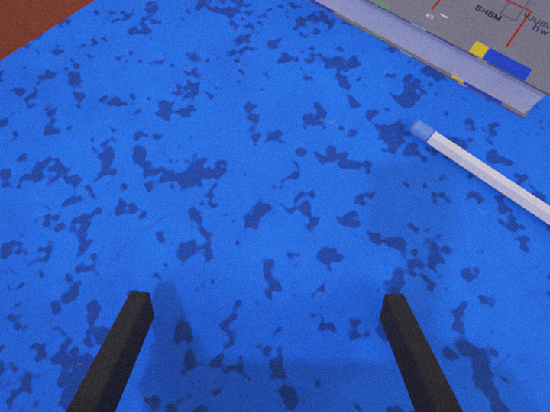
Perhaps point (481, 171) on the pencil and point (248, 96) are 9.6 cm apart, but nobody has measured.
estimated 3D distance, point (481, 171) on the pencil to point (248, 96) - 11.9 cm.
